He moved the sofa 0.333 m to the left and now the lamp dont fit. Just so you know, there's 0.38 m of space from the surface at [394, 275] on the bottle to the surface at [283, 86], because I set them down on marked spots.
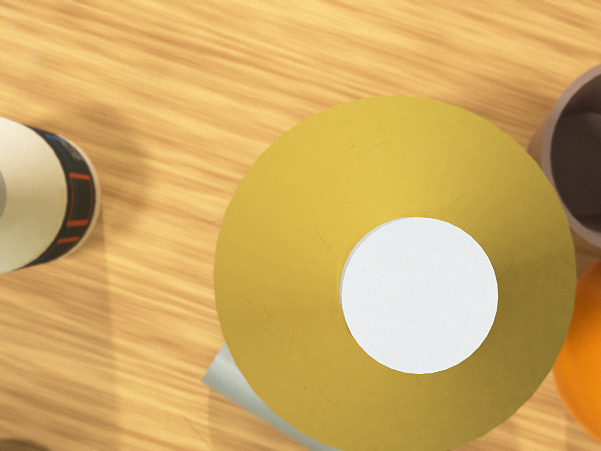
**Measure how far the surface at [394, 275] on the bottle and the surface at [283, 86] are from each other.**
0.38 m

